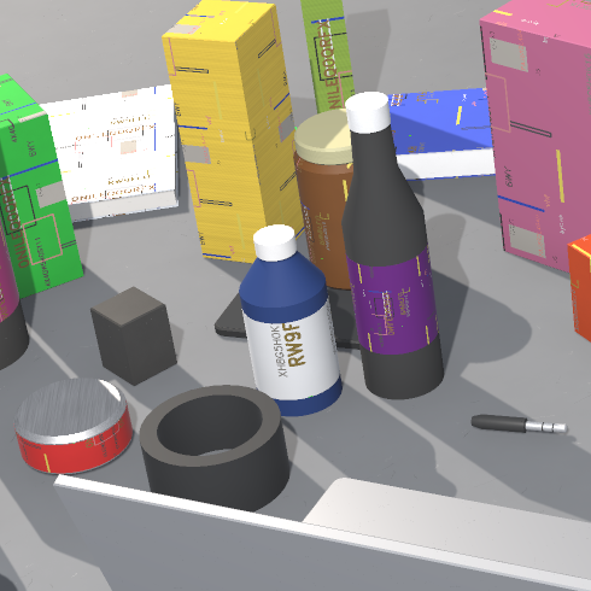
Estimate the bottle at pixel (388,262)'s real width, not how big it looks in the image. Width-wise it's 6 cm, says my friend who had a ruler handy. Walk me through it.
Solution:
Physical size ~ 6.0 cm (from the question)
Answer: 6.0 cm
